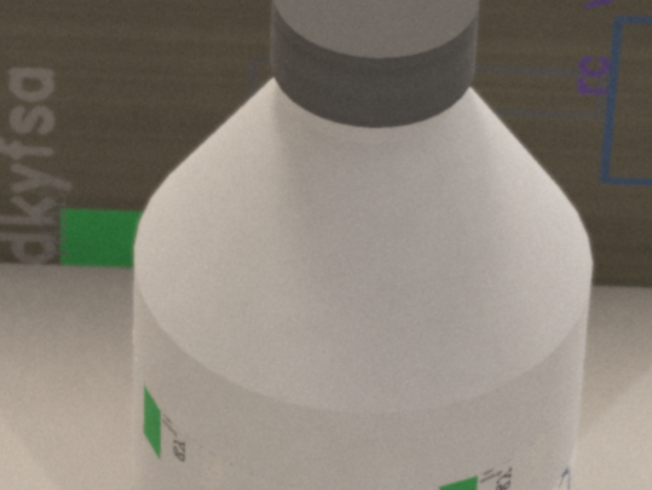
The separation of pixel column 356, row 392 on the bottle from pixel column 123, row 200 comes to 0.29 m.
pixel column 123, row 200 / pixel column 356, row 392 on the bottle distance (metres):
0.29
